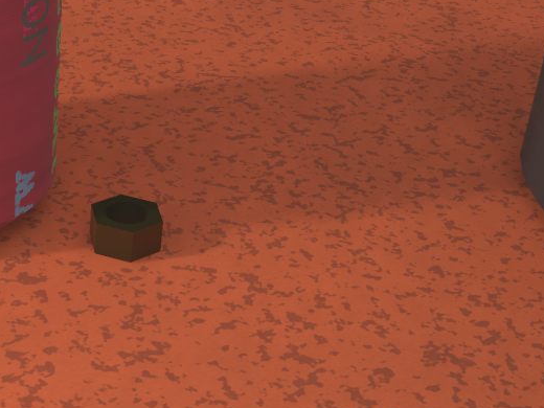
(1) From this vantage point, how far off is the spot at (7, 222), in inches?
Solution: about 8.9 inches
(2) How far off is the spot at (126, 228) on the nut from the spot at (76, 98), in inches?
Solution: about 2.9 inches
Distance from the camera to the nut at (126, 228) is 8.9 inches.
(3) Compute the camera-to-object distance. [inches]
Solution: 8.9 inches
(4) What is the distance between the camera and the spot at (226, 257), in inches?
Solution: about 9.2 inches
